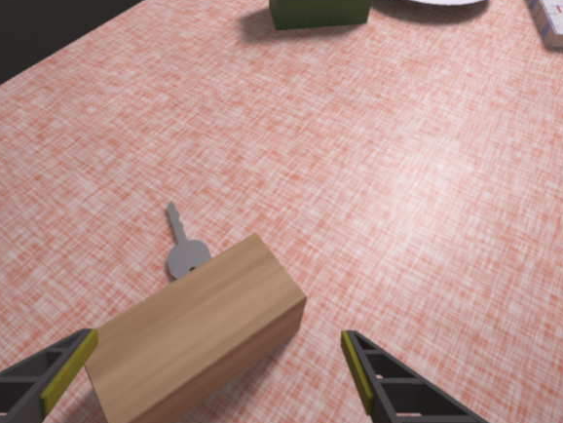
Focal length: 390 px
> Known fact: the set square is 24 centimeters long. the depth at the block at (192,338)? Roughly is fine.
Somewhere near 16 centimeters.
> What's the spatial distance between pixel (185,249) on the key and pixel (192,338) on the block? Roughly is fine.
They're about 8 centimeters apart.
